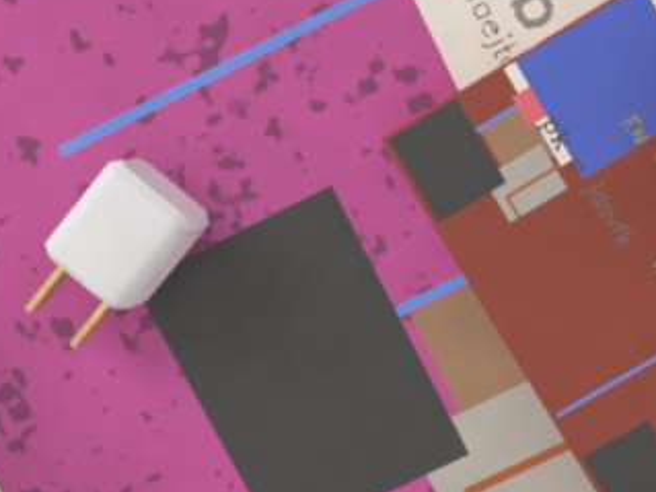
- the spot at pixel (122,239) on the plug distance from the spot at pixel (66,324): 37 mm
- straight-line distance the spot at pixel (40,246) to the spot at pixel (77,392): 37 mm
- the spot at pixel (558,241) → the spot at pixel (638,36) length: 49 mm
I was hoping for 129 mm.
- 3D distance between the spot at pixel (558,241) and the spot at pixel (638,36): 49 mm
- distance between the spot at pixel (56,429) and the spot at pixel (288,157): 89 mm
